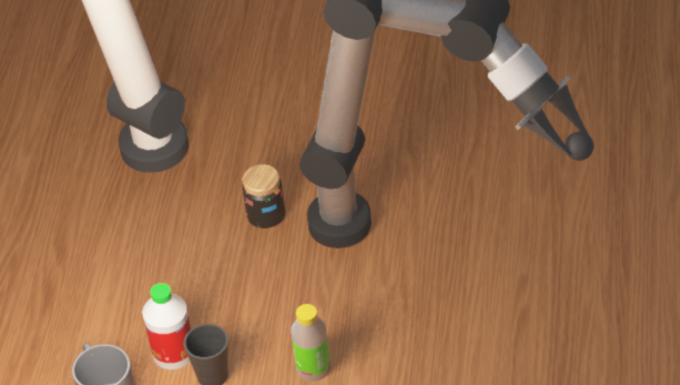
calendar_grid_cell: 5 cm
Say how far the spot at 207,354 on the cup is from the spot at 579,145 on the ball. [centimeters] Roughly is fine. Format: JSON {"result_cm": 65}
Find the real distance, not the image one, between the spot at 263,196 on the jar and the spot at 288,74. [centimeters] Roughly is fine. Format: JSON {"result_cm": 37}
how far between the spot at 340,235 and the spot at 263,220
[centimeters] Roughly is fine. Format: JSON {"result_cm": 13}
